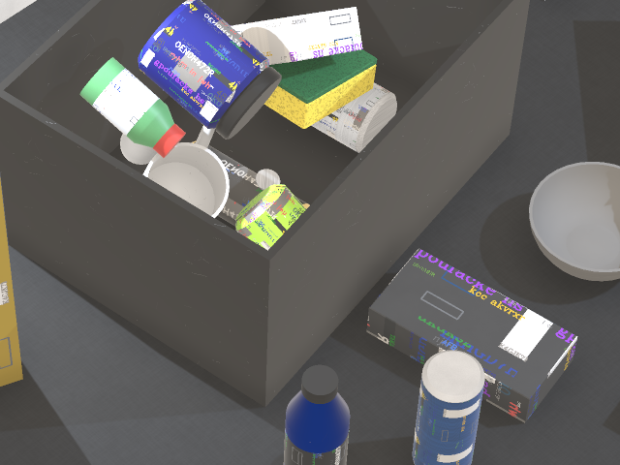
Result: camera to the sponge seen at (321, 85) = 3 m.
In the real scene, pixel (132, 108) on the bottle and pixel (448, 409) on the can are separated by 0.5 m, point to point.
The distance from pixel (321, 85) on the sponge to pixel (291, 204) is 0.2 m.
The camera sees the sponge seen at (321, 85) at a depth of 3 m.
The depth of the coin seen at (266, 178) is 3 m.
